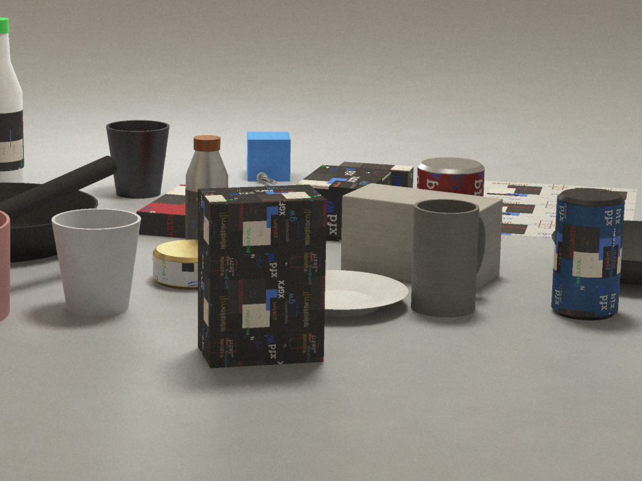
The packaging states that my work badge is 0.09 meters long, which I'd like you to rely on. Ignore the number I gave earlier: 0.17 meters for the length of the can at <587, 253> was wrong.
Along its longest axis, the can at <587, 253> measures 0.13 meters.
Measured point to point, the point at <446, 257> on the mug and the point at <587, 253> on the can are 0.14 meters apart.
